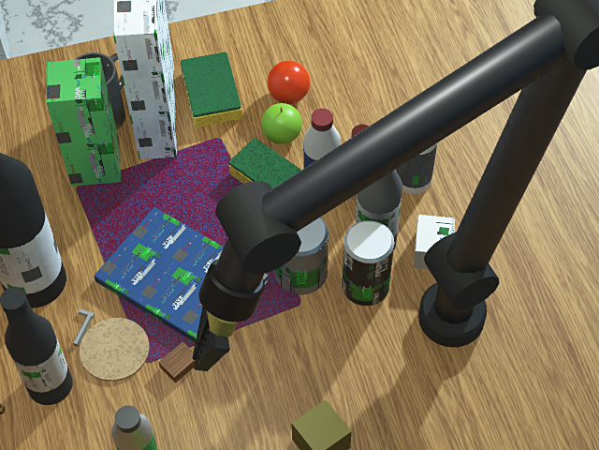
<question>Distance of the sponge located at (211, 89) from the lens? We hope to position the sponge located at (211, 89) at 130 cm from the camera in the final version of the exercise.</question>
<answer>The distance between the lens and the sponge located at (211, 89) is 178 cm.</answer>
